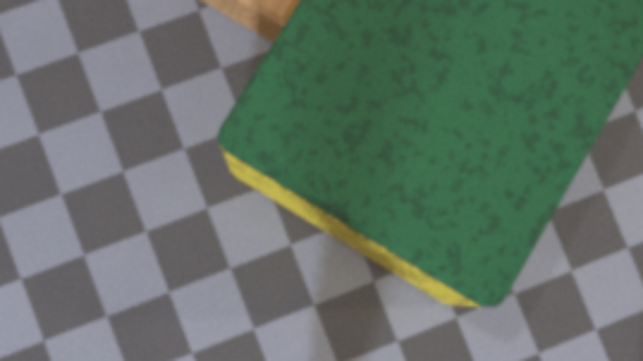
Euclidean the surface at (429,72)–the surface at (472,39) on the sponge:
0.01m
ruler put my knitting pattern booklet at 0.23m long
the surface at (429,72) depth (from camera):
0.15m
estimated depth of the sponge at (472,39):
0.15m
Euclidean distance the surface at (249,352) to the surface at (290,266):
0.02m
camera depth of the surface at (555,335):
0.18m
